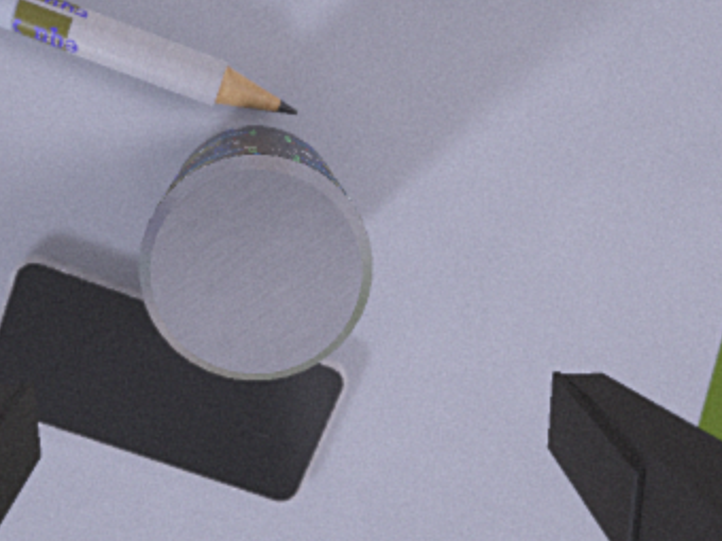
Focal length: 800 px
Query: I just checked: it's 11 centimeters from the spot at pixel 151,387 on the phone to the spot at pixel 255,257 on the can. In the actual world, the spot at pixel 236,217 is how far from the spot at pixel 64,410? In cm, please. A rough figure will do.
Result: 13 centimeters
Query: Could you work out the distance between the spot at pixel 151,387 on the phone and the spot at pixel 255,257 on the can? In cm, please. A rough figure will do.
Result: 11 centimeters
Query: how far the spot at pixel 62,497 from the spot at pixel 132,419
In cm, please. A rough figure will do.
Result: 5 centimeters
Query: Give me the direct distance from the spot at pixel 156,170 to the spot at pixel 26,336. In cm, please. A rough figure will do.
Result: 7 centimeters
